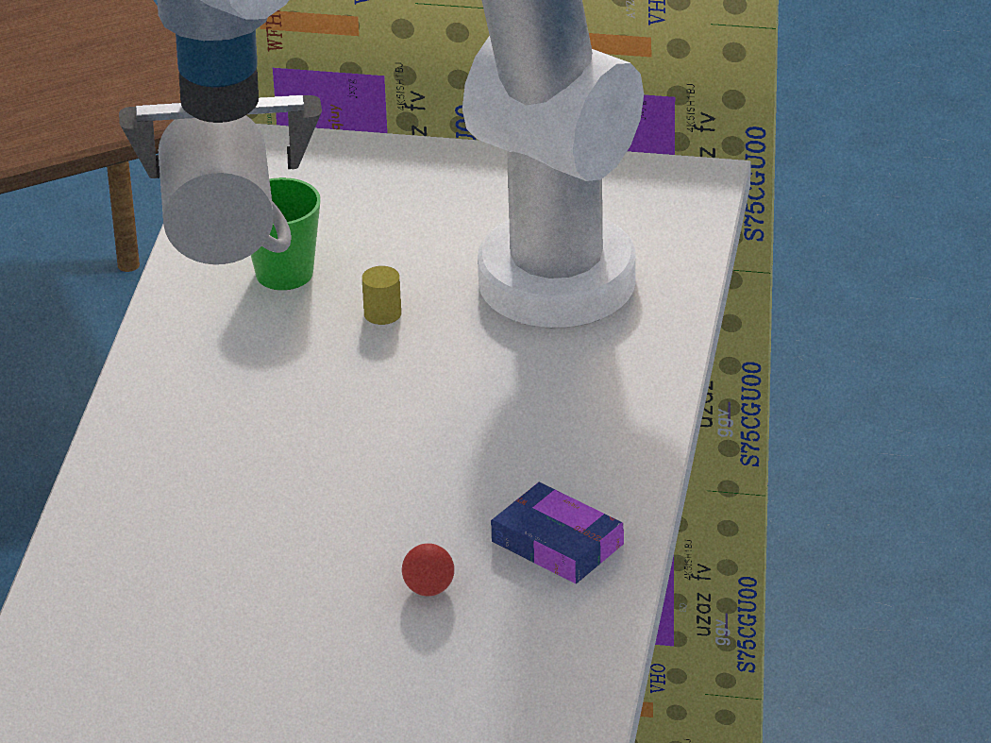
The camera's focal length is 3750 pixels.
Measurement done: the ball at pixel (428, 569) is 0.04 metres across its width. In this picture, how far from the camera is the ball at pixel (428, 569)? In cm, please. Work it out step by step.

True size ≈ 4.0 cm (from the question)
Edge pixels: (409, 588), (446, 551)
Size in pixels = √((446 − 409)² + (588 − 551)²) = 52 px
Depth = focal length × true size ÷ size in pixels = 3750 × 4.0 ÷ 52 = 288.5 cm
